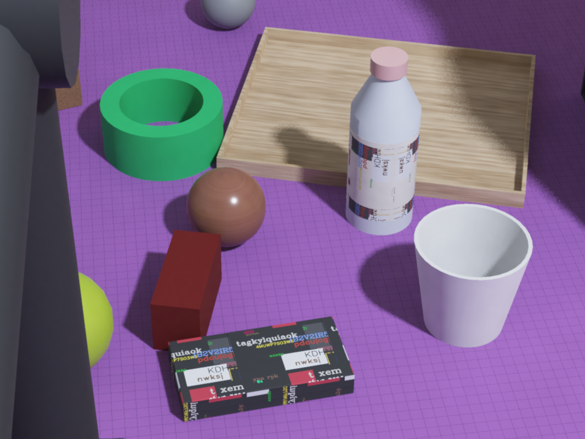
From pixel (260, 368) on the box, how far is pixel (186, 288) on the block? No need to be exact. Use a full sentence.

Measured point to point, pixel (260, 368) on the box and pixel (186, 288) on the block are 9 centimeters apart.

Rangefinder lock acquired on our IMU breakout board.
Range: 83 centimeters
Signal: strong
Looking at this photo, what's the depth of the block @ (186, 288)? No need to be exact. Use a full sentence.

The camera sees the block @ (186, 288) at a depth of 103 centimeters.

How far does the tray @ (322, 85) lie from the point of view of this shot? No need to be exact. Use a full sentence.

The camera is separated from the tray @ (322, 85) by 132 centimeters.

